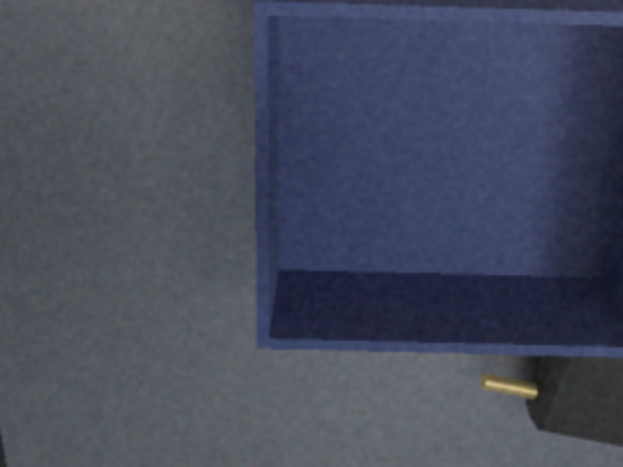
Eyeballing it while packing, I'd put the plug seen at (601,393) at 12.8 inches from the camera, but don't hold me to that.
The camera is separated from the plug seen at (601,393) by 9.3 inches.
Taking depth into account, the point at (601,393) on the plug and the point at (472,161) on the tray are 2.8 inches apart.
